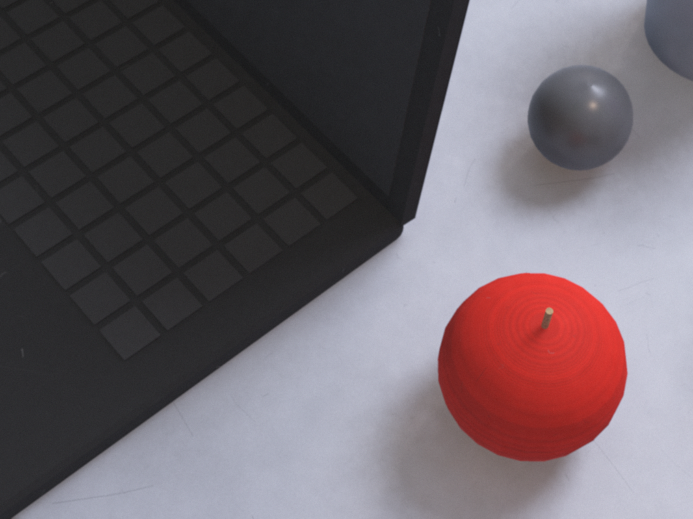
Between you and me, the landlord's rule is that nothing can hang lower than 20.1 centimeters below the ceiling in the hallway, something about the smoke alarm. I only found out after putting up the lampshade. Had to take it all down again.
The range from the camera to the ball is 48.6 centimeters.
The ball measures 4.2 centimeters across.
